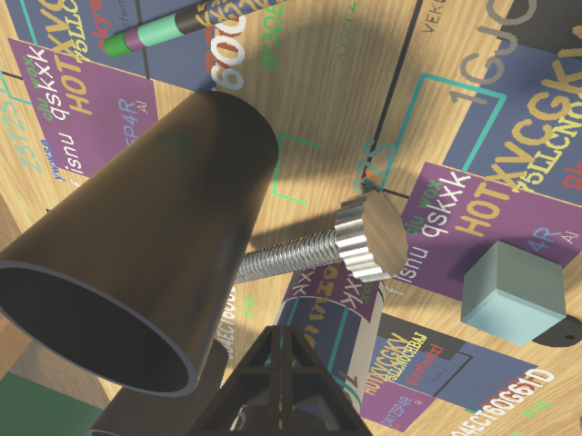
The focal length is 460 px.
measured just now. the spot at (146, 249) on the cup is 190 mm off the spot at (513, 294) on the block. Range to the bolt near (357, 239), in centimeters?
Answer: Measured from the camera, the bolt near (357, 239) is 24.4 centimetres away.
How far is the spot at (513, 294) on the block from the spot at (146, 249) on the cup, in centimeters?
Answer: The distance from the spot at (513, 294) on the block to the spot at (146, 249) on the cup is 19 centimetres.
